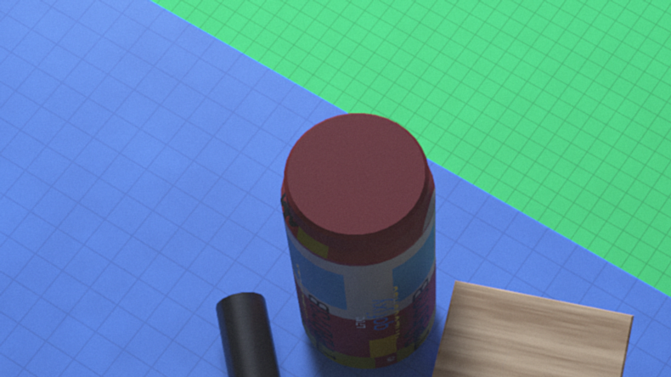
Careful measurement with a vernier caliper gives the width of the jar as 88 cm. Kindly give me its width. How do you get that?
88 cm can't be right, so I'll go by the picture.
Depth ≈ 81.3 cm
Edge pixels: (287, 241), (435, 241)
Apparent size = 435 − 287 = 148 px
Focal length ≈ 1710 px
Real size = depth × apparent size ÷ focal length = 81.3 × 148 ÷ 1710 = 7.0 cm
